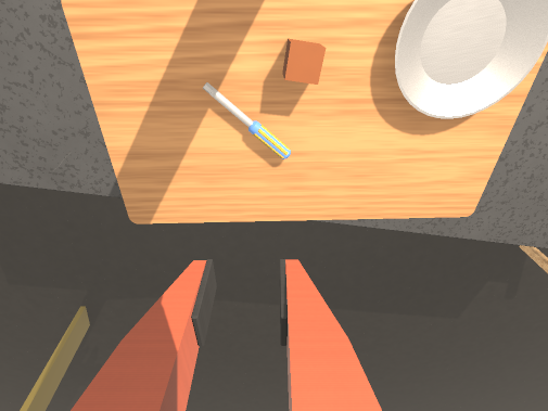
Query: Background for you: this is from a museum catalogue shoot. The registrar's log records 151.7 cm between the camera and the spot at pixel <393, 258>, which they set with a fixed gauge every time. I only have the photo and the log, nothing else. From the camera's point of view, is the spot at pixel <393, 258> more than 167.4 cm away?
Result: no
